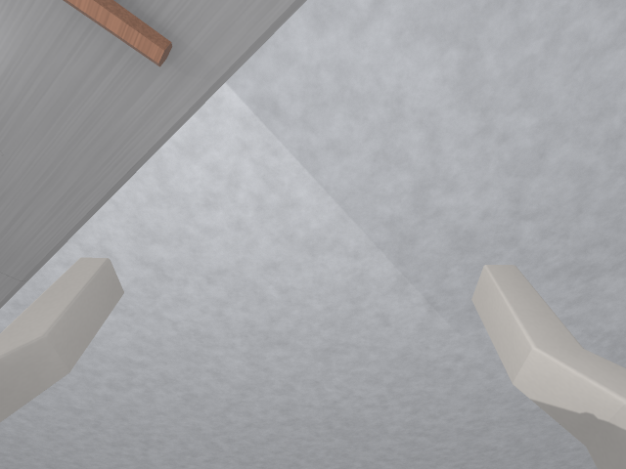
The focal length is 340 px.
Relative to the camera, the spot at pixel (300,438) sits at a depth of 193 centimeters.
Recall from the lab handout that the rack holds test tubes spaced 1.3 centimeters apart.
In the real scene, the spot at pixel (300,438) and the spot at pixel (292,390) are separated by 51 centimeters, point to point.
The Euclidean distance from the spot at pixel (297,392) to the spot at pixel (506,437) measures 128 centimeters.
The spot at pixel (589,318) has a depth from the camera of 134 centimeters.
